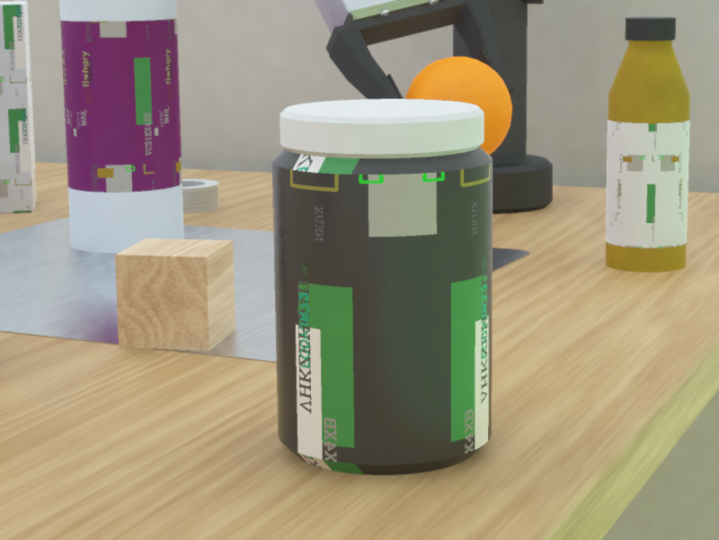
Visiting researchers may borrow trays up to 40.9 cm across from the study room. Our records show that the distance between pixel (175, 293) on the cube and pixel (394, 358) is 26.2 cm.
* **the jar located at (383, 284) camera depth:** 68.3 cm
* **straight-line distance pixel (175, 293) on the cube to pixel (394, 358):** 26.2 cm
